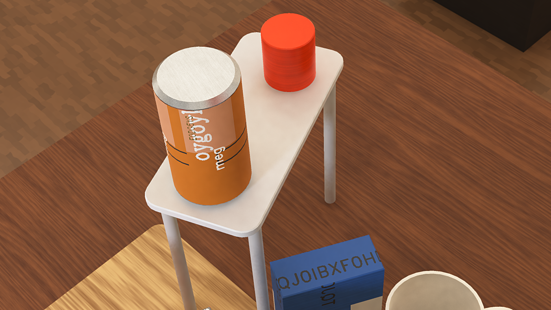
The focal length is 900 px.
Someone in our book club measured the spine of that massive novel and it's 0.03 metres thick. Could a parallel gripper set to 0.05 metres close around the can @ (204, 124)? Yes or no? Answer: no
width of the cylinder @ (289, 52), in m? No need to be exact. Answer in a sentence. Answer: I'd put it at 0.05 metres.
